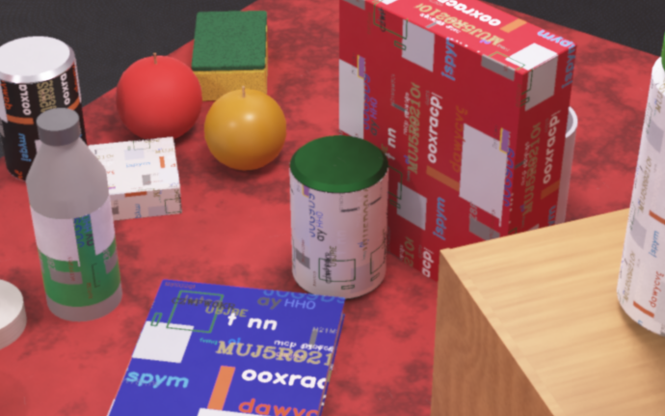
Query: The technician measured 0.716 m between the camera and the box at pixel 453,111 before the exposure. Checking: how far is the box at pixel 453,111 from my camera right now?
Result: 0.716 m
